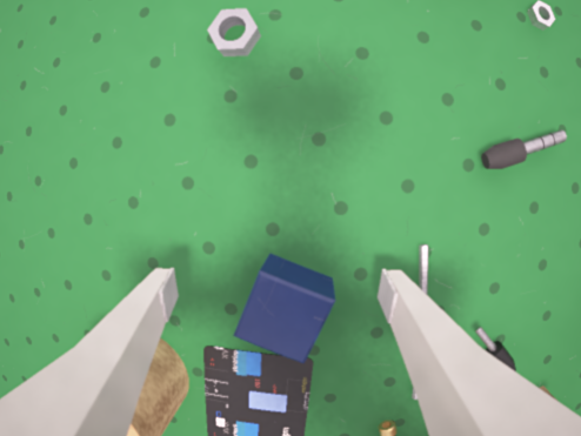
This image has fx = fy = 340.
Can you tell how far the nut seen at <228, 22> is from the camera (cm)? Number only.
13.2
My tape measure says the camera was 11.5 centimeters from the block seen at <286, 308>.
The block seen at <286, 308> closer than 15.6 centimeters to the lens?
Yes
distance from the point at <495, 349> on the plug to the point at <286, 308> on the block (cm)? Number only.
10.5
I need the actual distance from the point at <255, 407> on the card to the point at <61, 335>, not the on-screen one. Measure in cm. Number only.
11.7
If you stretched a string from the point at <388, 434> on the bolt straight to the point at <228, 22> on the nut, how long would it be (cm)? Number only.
20.4
